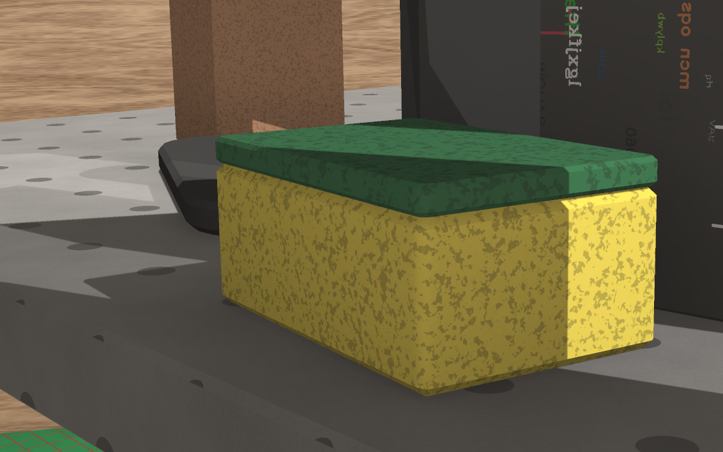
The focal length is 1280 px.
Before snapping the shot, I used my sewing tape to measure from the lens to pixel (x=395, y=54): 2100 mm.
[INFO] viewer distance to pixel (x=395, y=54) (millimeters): 2100
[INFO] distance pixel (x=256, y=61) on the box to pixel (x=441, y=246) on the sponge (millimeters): 262
